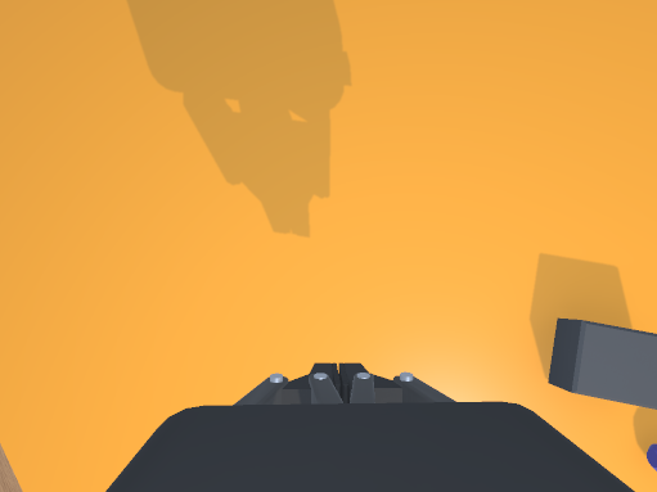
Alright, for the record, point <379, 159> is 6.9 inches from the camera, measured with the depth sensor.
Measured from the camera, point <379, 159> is 6.9 inches away.
